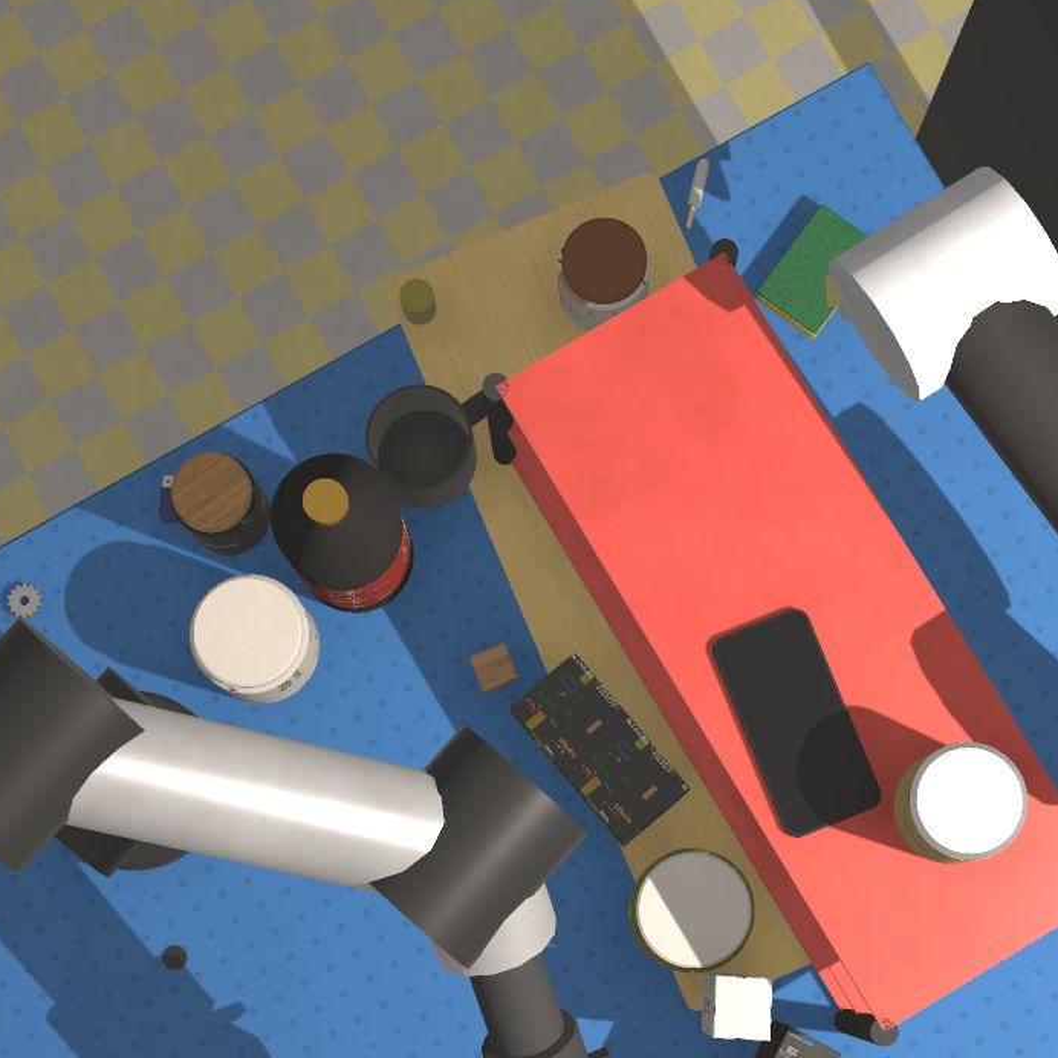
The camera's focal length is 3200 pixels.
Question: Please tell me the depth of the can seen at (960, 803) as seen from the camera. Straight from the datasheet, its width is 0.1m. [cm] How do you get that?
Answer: Physical size ≈ 10.0 cm (as stated)
Endpoints: (901, 834), (1020, 775)
Size in pixels = √((1020 − 901)² + (834 − 775)²) = 133 px
Distance from the camera = focal length × physical size / size in pixels = 3200 × 10.0 / 133 = 240.6 cm
